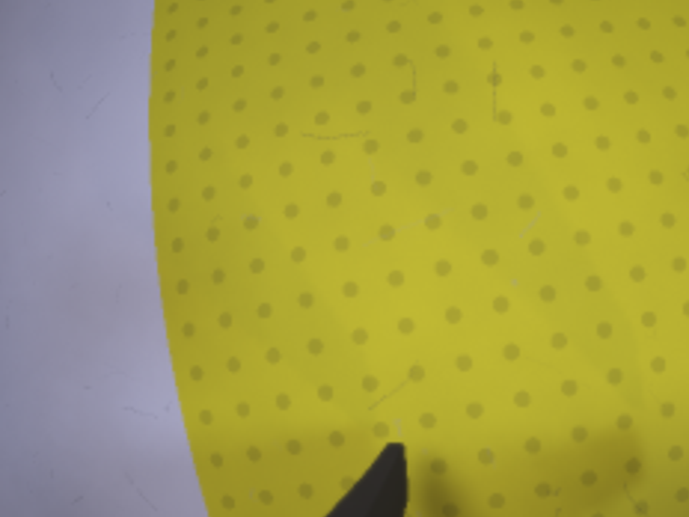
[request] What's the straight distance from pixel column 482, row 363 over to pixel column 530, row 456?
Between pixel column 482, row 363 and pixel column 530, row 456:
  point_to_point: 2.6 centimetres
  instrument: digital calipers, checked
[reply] 2.6 centimetres.
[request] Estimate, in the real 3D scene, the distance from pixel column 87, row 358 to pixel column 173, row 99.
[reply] 8.2 centimetres.
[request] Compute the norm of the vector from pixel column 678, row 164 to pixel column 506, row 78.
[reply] 5.2 centimetres.
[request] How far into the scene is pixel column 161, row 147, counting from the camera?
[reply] 15.7 centimetres.
